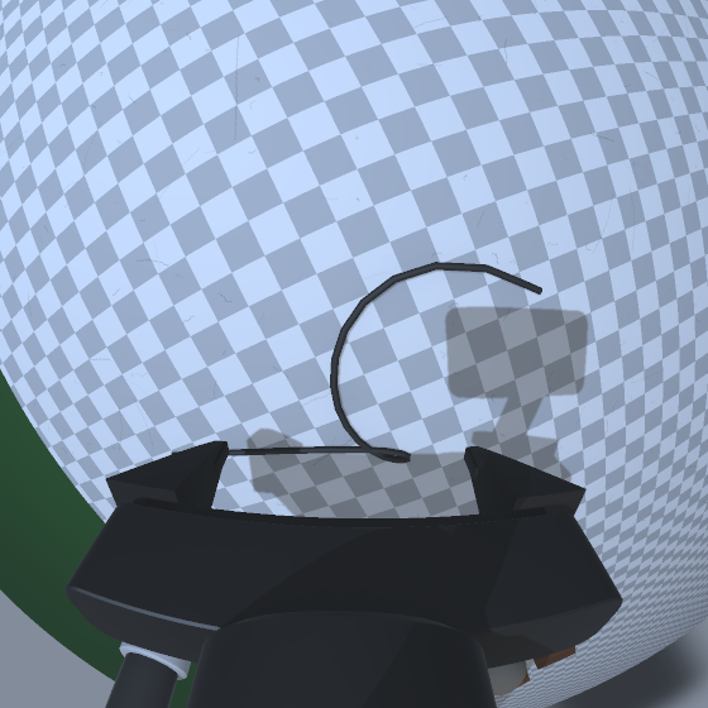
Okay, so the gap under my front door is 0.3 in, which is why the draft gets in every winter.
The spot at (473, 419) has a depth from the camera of 7.1 in.
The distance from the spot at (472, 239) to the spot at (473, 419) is 3.5 in.
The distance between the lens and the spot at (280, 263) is 6 in.
